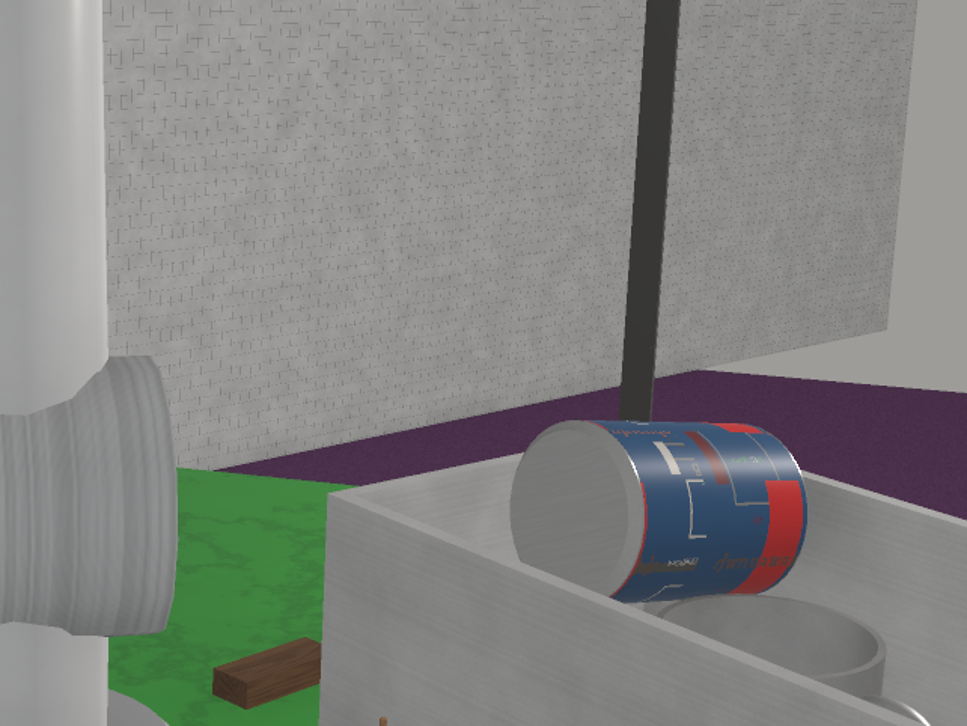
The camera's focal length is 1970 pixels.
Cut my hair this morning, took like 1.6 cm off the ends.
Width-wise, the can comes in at 7.1 cm.
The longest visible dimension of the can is 12.6 cm.
